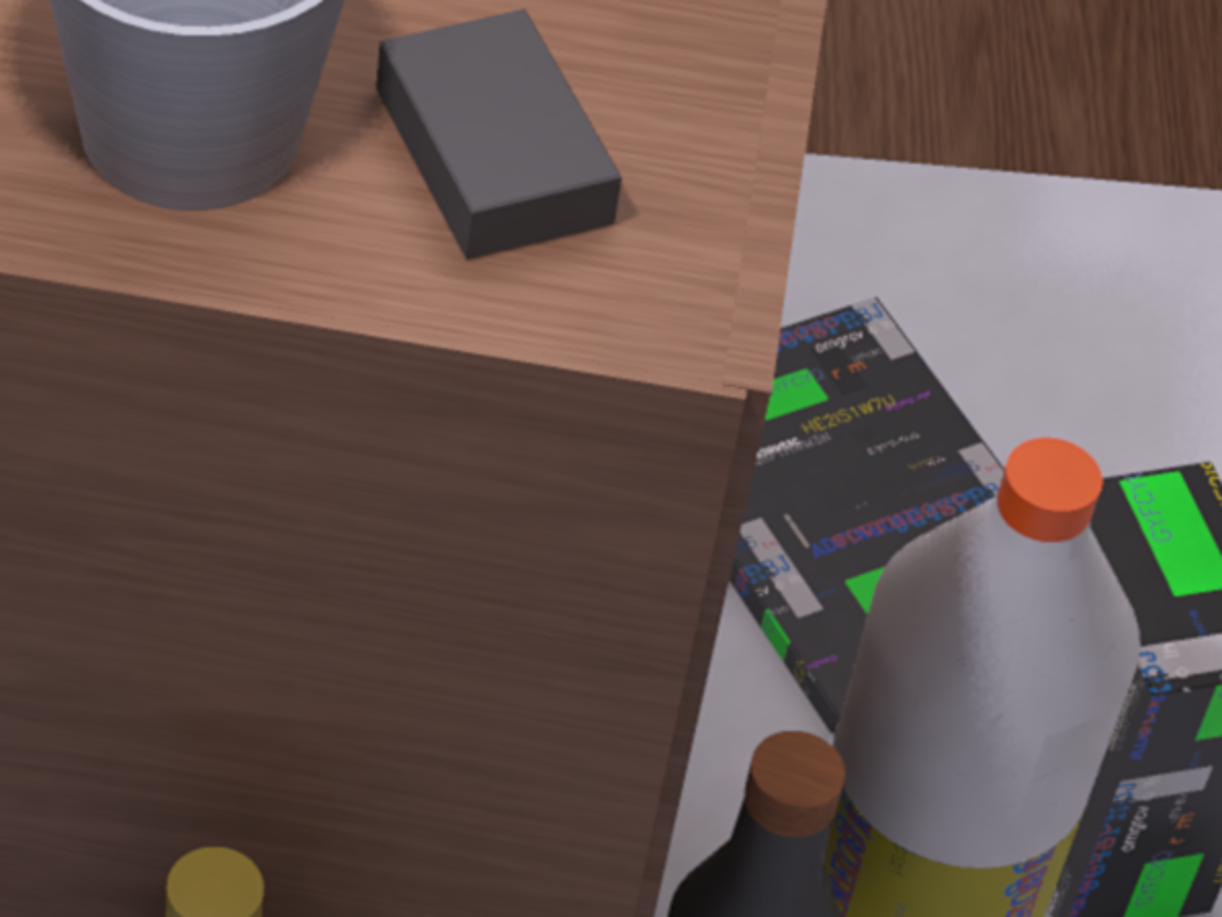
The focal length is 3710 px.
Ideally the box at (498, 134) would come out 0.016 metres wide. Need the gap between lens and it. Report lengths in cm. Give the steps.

Actual size ≈ 4.9 cm
Endpoints: (420, 173), (572, 92)
Size in pixels = √((572 − 420)² + (173 − 92)²) = 172 px
Distance = focal length × actual size / size in pixels = 3710 × 4.9 / 172 = 105.7 cm
